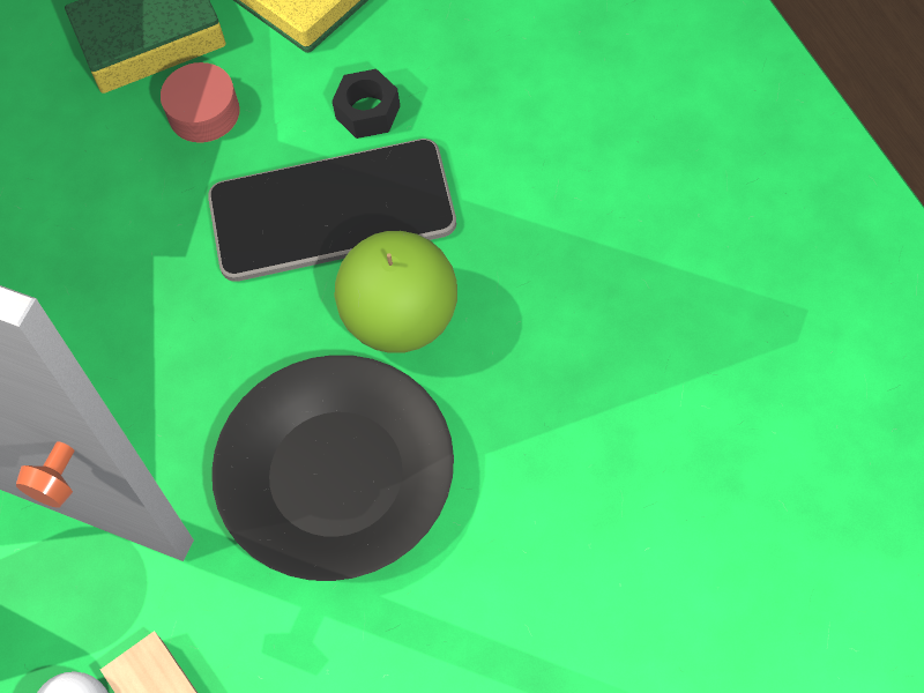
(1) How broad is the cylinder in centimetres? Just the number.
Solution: 4.7
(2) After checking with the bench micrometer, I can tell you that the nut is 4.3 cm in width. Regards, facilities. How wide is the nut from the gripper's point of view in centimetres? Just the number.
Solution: 4.3
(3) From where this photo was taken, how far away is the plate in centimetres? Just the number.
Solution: 90
